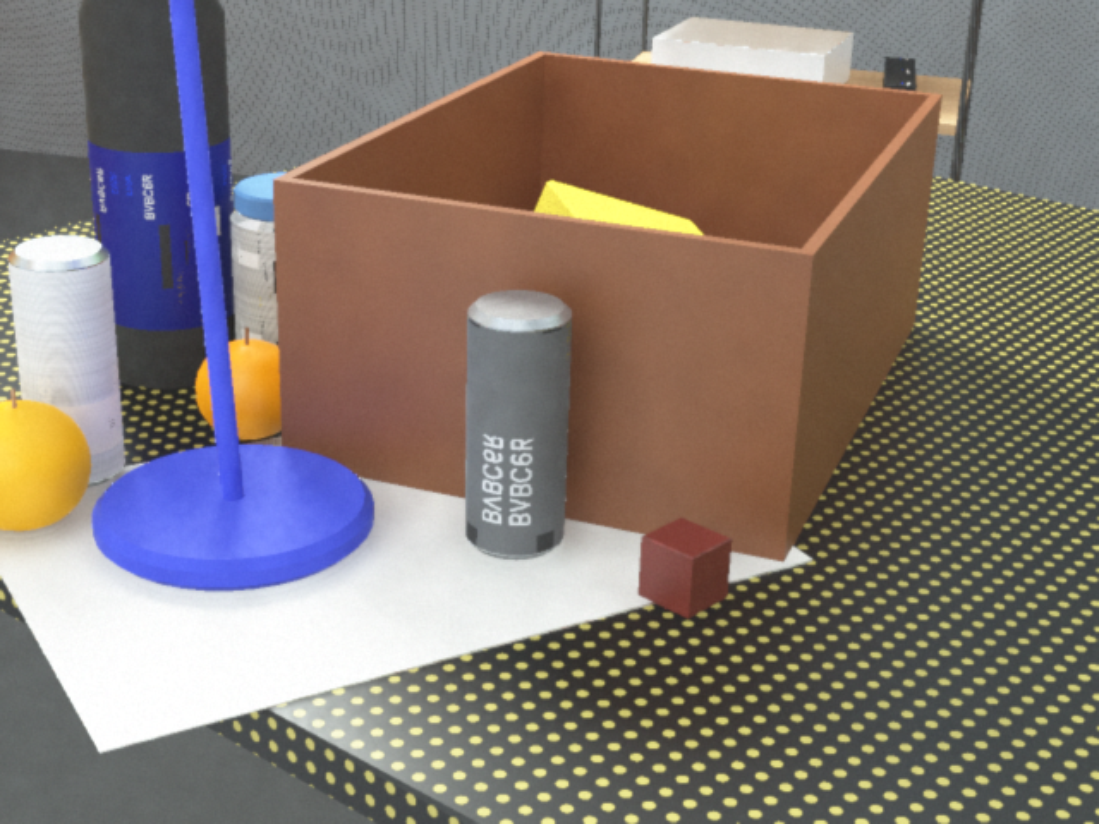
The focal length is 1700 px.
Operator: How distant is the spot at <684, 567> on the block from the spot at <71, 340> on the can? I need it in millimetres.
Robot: 353 mm.
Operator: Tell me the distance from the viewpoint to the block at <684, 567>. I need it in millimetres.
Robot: 829 mm.
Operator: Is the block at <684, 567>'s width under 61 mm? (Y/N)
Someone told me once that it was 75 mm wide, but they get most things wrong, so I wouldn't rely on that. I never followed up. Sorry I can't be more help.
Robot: Y.
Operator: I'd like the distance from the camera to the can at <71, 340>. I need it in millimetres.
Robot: 914 mm.
